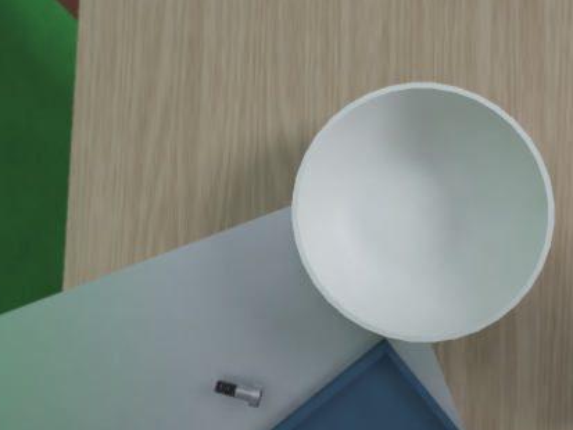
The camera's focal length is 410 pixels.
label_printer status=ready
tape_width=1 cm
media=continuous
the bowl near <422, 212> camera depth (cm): 24
